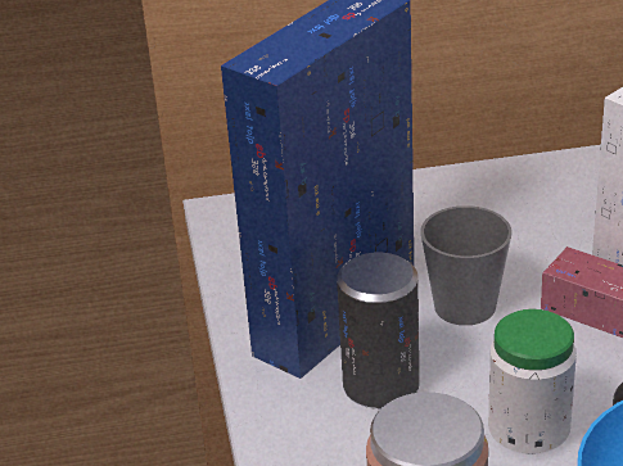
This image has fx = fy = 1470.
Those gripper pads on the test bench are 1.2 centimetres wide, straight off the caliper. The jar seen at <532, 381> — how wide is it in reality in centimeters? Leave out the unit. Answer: 6.6
